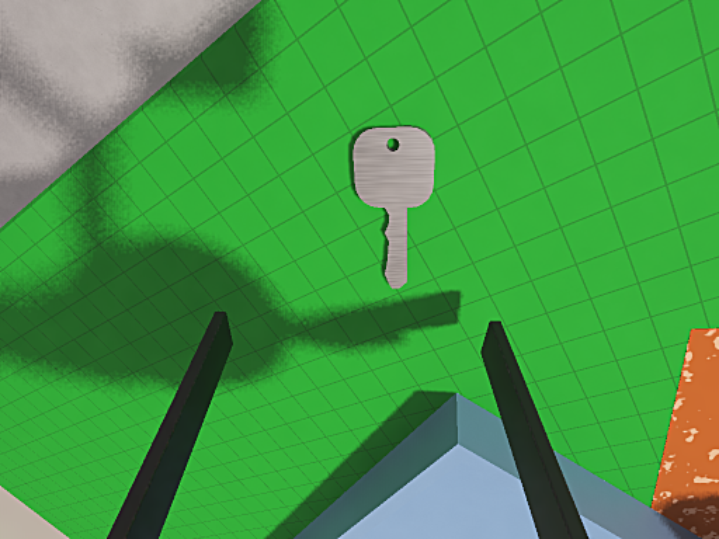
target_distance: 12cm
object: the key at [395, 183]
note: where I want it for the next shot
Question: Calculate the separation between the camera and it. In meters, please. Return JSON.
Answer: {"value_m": 0.127}

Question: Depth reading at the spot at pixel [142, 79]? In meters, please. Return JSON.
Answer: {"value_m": 0.829}

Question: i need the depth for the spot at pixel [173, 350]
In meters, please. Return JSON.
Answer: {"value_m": 0.19}

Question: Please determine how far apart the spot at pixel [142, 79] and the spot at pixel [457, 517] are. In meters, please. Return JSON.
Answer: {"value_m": 0.96}

